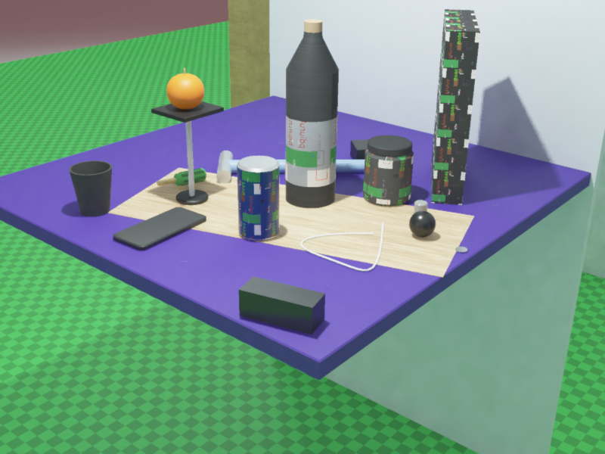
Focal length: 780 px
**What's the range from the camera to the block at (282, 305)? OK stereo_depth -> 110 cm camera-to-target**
110 cm

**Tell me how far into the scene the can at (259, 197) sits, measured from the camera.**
132.6 cm

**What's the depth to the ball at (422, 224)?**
135.9 cm

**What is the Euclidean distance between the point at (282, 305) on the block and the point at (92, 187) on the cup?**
50.8 cm

